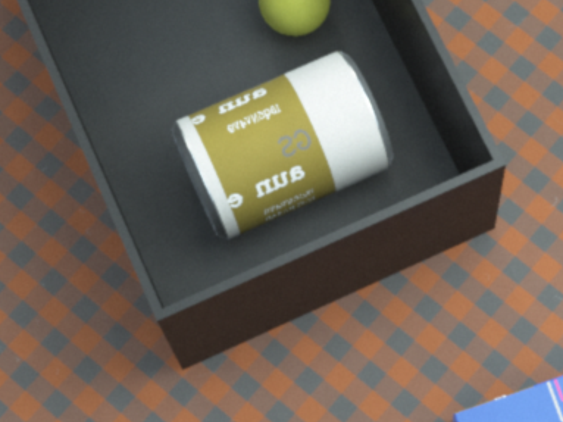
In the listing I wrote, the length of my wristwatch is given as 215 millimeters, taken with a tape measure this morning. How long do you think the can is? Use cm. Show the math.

Depth ~ 103.0 cm
Endpoints: (193, 184), (375, 103)
Apparent span = sqrt((375 - 193)**2 + (184 - 103)**2) = 199 px
Focal length ~ 1850 px
Actual span = depth * apparent span / focal length = 103.0 * 199 / 1850 = 11.1 cm
